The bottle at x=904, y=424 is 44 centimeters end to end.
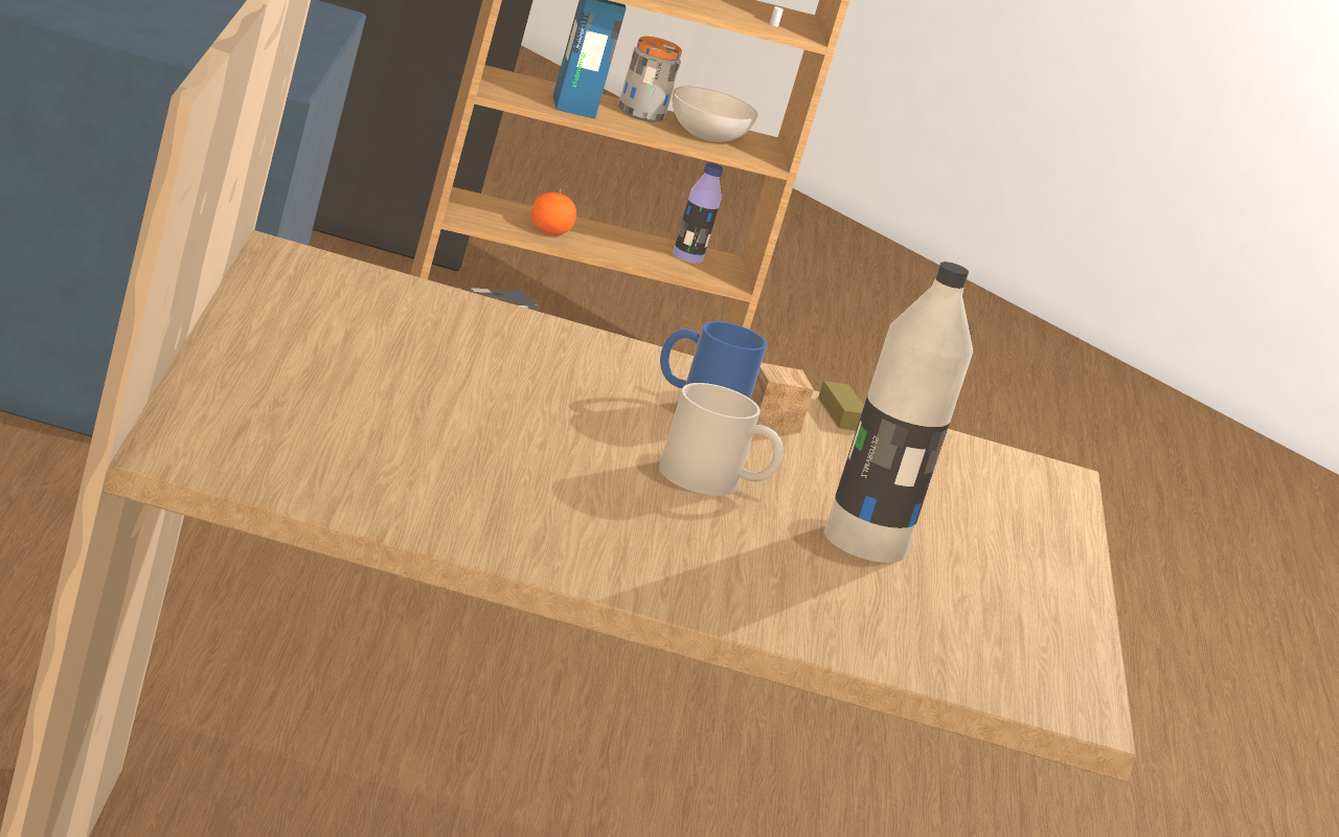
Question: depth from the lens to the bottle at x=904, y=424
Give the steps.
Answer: Actual size ≈ 44.0 cm (given)
Edges: (859, 557), (956, 264)
Size in the image = √((956 − 859)² + (557 − 264)²) = 309 px
Focal length ≈ 3440 px
Depth = focal length × actual size / size in the image = 3440 × 44.0 / 309 = 489.8 cm
